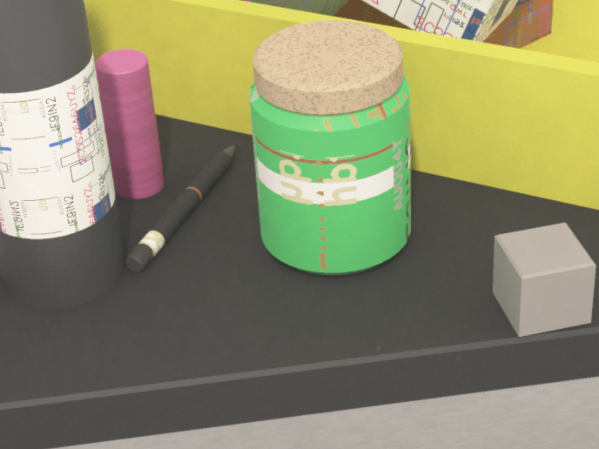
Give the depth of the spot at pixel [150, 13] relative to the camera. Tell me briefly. Roughly 75.7 cm from the viewpoint.
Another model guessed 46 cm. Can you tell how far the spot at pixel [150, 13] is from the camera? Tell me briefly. It's about 75.7 cm away.
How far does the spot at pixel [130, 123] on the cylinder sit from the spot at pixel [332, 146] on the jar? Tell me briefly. approx 13.3 cm
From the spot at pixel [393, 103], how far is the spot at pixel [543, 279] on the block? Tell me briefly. approx 10.3 cm
